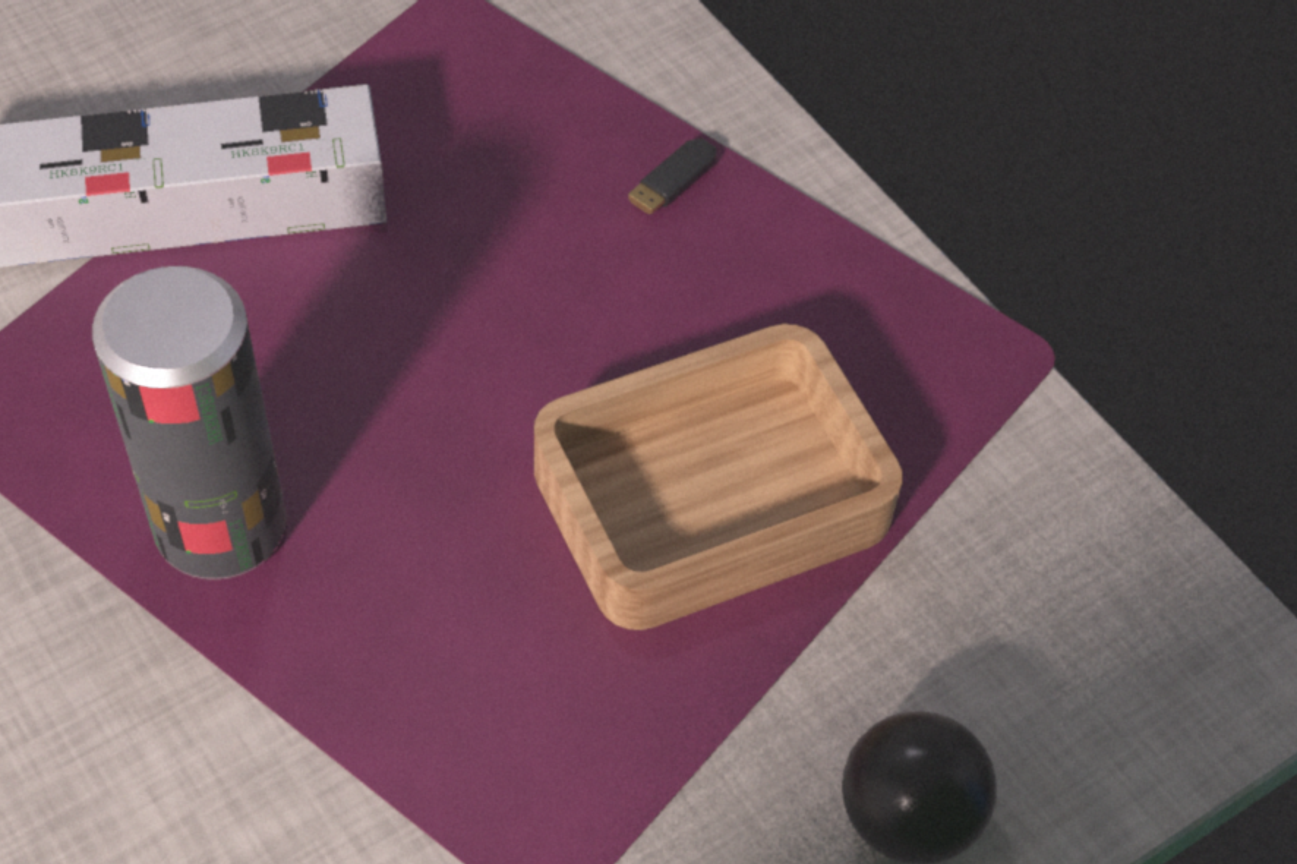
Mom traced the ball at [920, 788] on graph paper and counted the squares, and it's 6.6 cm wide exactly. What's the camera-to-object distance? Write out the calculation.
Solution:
Real size = 6.6 cm (your figure)
Opposite edges: (865, 734), (973, 843)
Size in the image = sqrt((973 - 865)^2 + (843 - 734)^2) = 153 px
Focal length ≈ 1980 px
Depth = focal length * real size / size in the image = 1980 * 6.6 / 153 = 85.4 cm
